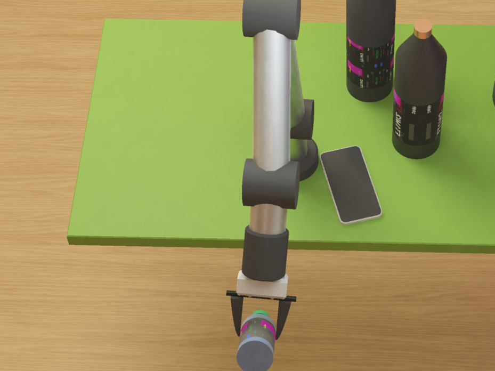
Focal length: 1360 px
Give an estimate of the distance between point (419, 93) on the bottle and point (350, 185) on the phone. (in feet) 0.7 feet
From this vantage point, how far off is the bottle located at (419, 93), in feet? 7.6 feet
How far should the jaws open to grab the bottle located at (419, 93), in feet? 0.3 feet
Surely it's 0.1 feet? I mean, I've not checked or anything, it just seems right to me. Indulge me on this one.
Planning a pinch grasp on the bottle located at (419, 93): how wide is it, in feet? 0.3 feet
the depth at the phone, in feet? 8 feet
